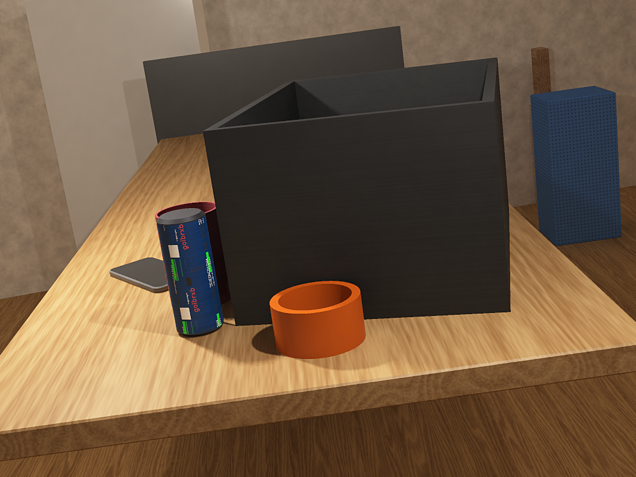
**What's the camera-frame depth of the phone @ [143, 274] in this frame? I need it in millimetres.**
1218

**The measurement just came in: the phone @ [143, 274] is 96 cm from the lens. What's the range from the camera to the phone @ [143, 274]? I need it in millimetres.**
960

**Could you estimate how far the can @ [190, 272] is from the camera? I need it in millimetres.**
763

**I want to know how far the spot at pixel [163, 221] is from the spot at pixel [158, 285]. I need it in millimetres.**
173

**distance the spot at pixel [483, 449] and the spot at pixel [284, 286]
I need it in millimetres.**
1087

